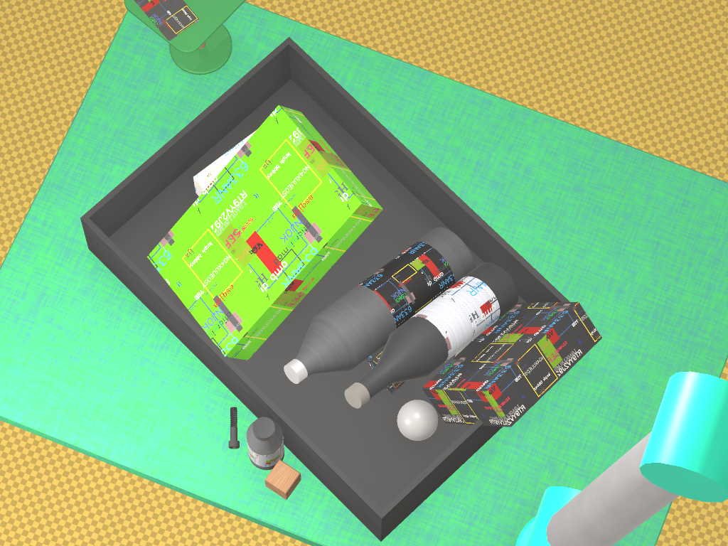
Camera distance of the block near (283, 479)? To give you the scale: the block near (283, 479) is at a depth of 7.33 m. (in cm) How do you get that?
Distance = 733.0 cm, as given
There's nothing to calculate: the depth is 733.0 cm.
